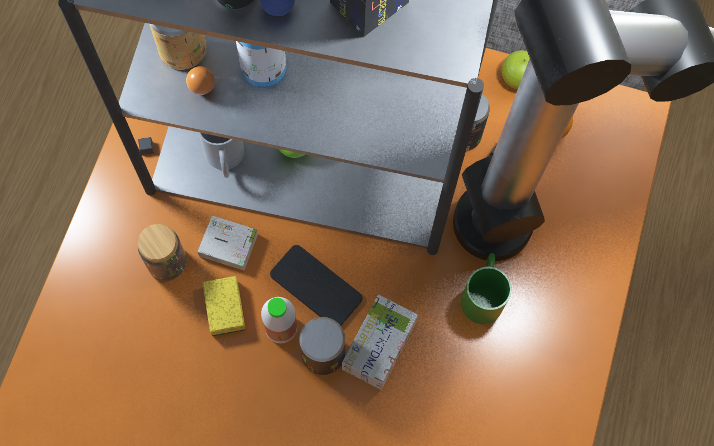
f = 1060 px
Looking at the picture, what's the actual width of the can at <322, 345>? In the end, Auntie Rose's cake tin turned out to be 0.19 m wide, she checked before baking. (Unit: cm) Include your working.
Depth ~ 170.5 cm
Opposite edges: (300, 346), (345, 346)
Size in the image = 345 - 300 = 45 px
True size = depth * size in the image / focal length = 170.5 * 45 / 1060 = 7.2 cm
